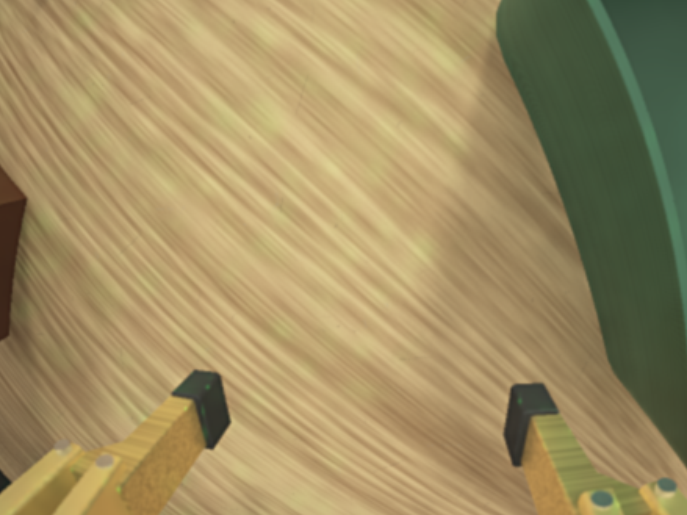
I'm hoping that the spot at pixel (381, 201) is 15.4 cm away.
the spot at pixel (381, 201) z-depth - 14.4 cm
